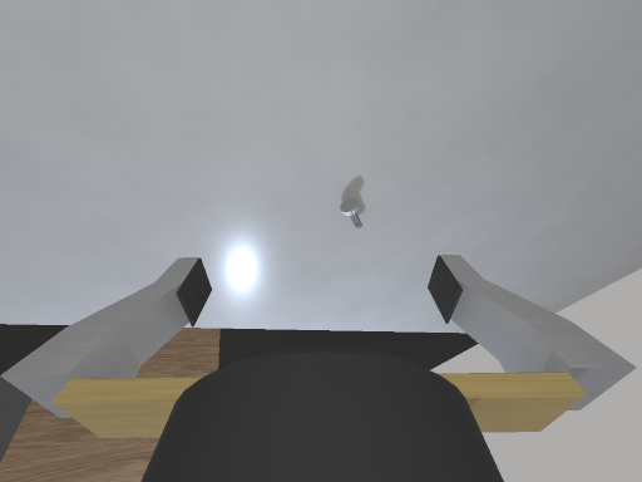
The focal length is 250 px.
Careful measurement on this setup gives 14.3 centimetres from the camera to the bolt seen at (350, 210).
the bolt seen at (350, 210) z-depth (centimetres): 14.3
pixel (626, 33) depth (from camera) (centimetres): 11.8
